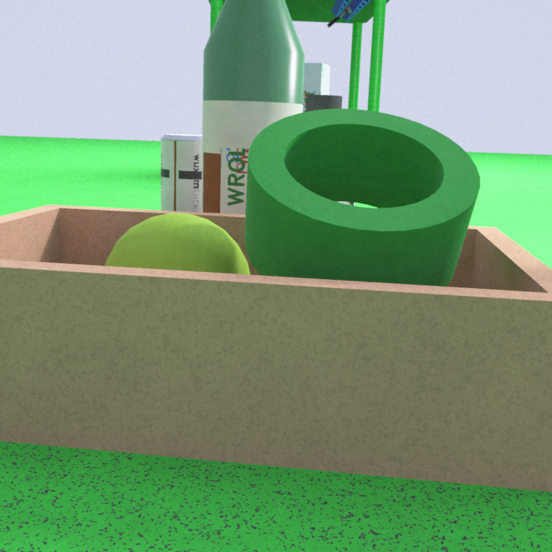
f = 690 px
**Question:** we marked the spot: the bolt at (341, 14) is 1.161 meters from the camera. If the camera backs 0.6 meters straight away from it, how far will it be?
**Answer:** 1.761 meters

